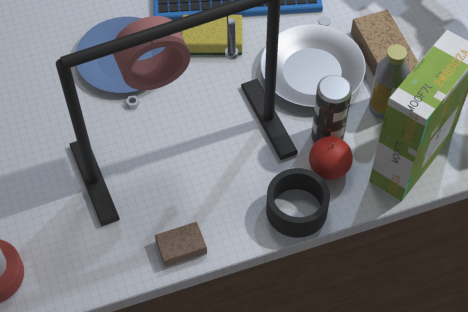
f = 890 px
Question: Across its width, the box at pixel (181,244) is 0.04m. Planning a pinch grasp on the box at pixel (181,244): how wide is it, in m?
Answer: You said it's 0.04m.

